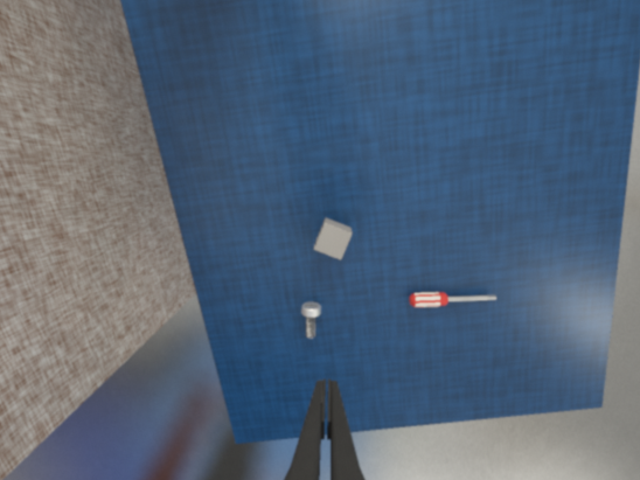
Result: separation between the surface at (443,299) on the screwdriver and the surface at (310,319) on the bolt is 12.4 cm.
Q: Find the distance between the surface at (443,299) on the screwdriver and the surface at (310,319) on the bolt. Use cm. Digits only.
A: 12.4
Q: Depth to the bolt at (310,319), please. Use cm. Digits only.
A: 29.6
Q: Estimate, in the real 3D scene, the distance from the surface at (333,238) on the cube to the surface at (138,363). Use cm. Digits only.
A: 107.7
